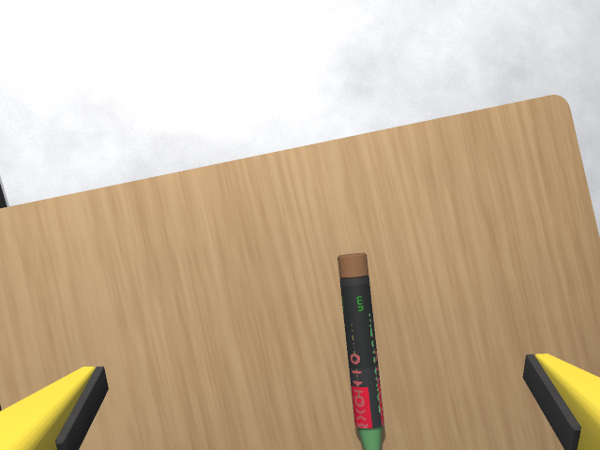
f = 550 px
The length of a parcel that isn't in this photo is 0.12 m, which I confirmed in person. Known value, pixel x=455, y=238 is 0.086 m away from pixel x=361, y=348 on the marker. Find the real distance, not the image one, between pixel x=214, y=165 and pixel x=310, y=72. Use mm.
It comes to 78 millimeters.
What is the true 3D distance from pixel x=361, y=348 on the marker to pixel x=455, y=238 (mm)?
Straight line: 86 millimeters.
